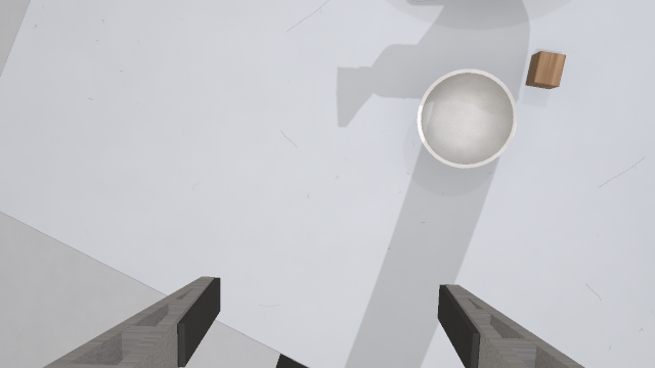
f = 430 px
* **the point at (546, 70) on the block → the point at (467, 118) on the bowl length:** 0.07 m
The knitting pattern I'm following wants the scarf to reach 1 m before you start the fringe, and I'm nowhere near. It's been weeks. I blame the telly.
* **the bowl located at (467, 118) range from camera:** 0.366 m
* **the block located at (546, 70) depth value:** 0.345 m
